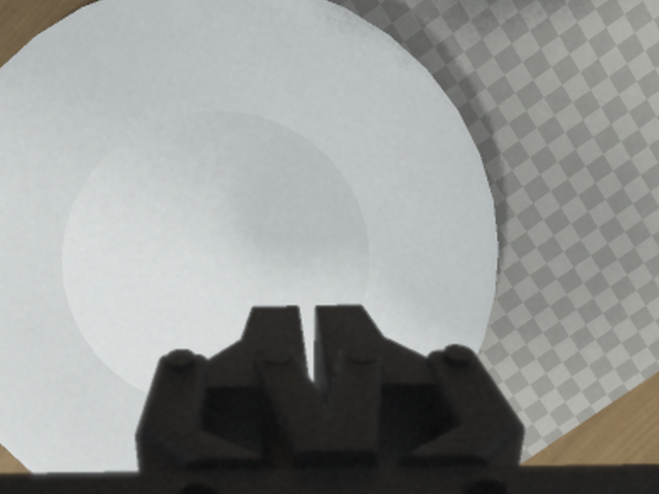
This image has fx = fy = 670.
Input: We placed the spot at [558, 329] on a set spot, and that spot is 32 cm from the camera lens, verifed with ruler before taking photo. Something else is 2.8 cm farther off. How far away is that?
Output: 34.8 cm.
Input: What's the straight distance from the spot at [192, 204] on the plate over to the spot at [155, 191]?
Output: 1.6 cm.
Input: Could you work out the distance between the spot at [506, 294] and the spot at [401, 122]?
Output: 9.5 cm.
